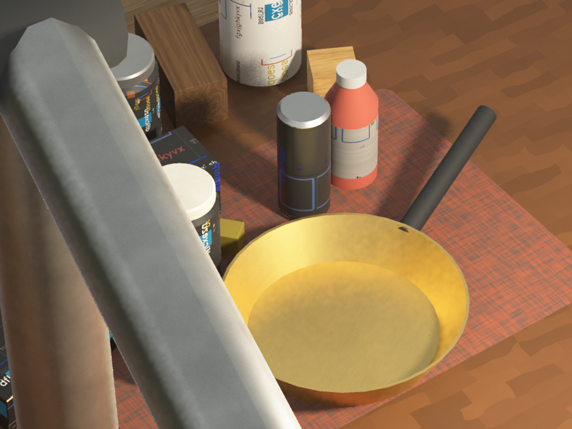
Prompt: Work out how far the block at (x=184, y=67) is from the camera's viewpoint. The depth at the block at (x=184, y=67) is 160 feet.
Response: 160 feet can't be right. It looks like about 9.2 feet.

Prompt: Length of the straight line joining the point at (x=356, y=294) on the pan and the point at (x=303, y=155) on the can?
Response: 0.5 feet

